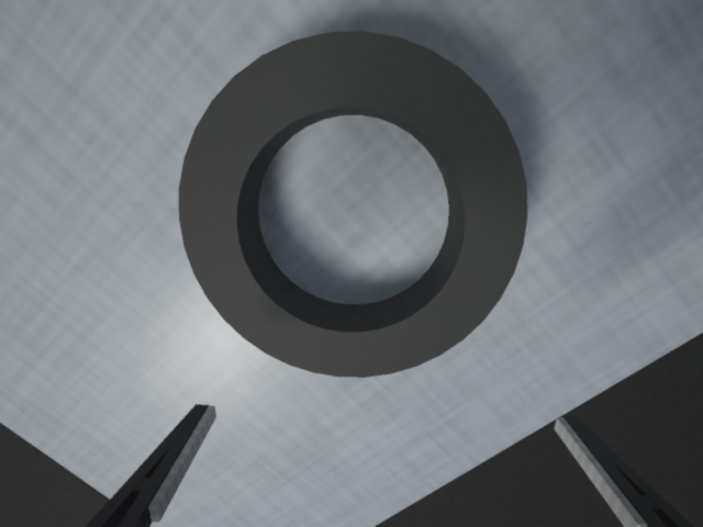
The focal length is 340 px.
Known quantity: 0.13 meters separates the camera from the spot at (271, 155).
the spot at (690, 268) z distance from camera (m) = 0.142
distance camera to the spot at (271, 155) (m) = 0.13
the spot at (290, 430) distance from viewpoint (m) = 0.178
